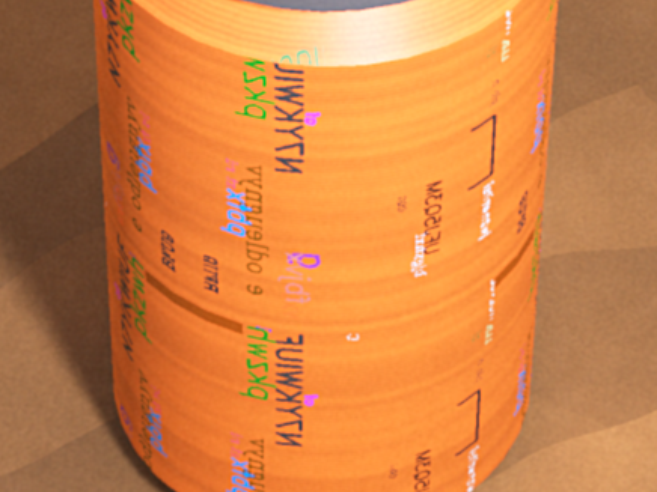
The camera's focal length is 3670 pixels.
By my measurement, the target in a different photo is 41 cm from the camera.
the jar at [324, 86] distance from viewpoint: 46 cm
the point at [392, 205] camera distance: 47.8 cm
